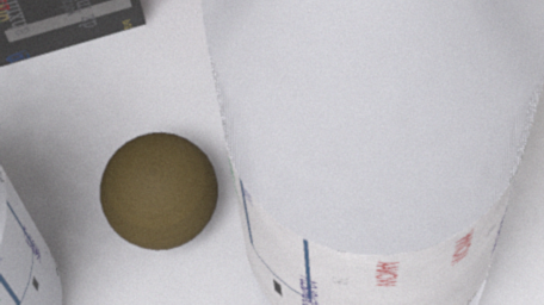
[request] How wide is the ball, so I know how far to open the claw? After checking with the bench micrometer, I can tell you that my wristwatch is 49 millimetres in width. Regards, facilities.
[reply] Something like 42 millimetres.
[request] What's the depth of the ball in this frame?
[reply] Around 585 millimetres.
